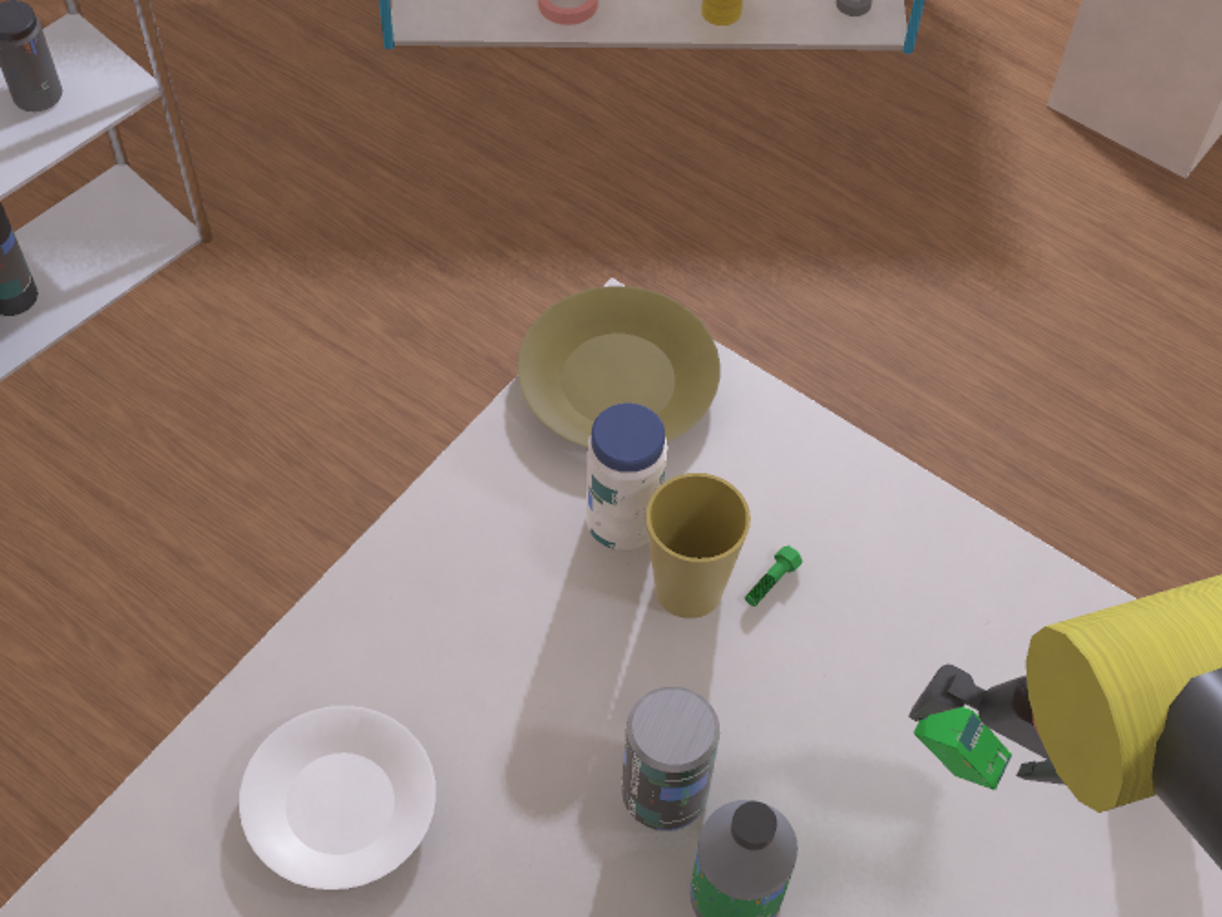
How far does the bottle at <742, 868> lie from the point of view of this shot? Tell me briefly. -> Roughly 118.8 centimeters from the viewpoint.
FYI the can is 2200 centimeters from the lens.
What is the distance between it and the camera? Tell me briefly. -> It looks closer to 122.3 centimeters, so I'd double-check that 2200 centimeters.
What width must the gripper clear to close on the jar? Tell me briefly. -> It measures about 5.9 centimeters.
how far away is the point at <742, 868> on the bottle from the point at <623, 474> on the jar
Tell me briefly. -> ~32.4 centimeters
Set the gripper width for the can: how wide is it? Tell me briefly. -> Probably around 6.1 centimeters.
